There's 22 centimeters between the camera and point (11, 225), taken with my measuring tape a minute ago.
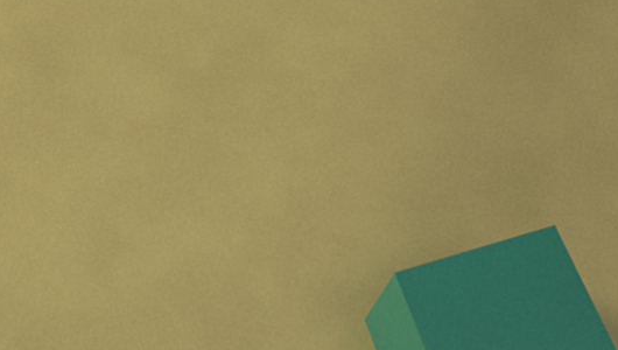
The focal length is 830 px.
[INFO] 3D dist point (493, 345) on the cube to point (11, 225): 12.9 centimeters
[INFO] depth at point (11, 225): 22 centimeters
